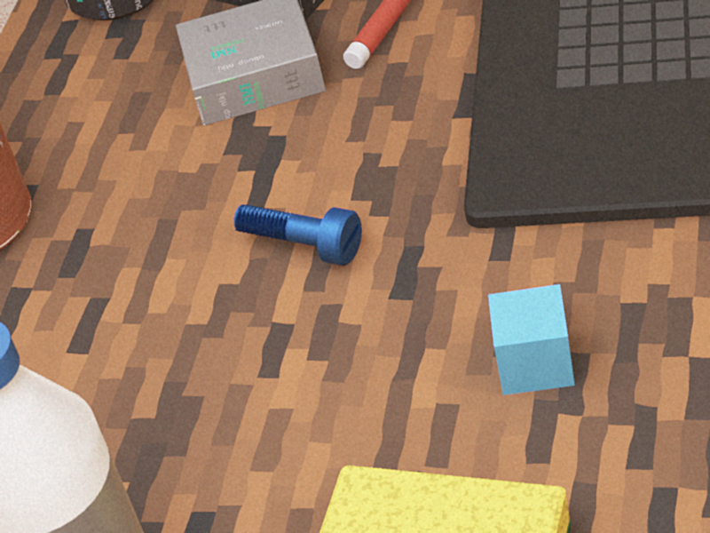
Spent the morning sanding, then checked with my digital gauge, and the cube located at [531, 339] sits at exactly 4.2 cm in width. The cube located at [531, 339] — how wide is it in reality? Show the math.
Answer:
Actual size = 4.2 cm (given)
Answer: 4.2 cm
